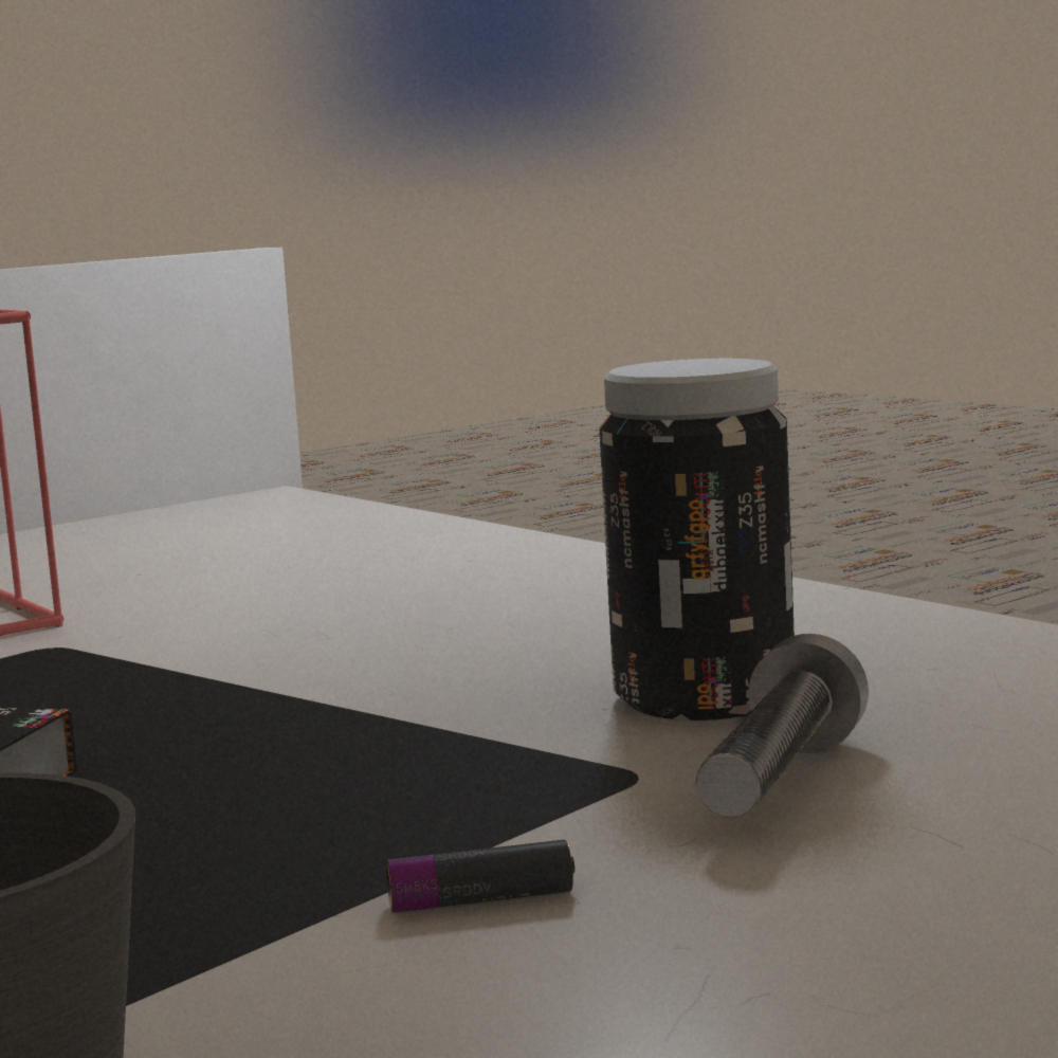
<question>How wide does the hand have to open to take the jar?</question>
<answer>Close to 6.6 cm.</answer>
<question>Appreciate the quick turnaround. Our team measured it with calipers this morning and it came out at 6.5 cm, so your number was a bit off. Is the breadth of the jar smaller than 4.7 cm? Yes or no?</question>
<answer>no</answer>
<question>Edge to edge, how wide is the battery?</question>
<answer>1.4 cm wide.</answer>
